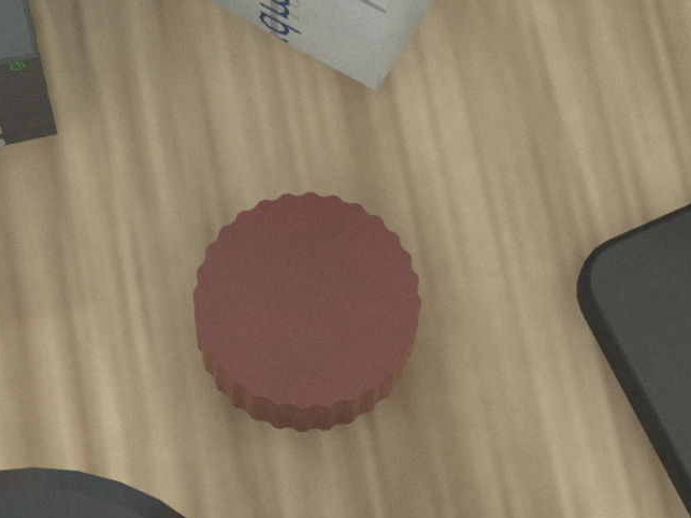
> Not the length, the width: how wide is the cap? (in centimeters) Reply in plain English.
It's about 4.4cm across.
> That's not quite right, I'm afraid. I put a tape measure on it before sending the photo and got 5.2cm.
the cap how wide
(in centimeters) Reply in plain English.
It's 5.2cm.
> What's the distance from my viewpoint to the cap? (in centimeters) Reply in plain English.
The depth is 47.6cm.
